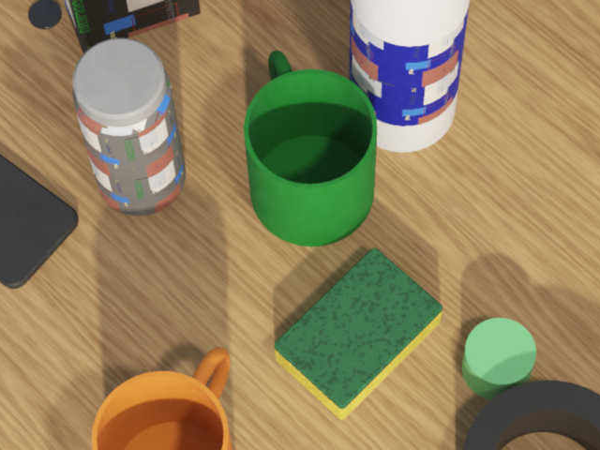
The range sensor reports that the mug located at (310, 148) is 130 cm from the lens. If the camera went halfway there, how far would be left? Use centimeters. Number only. 65
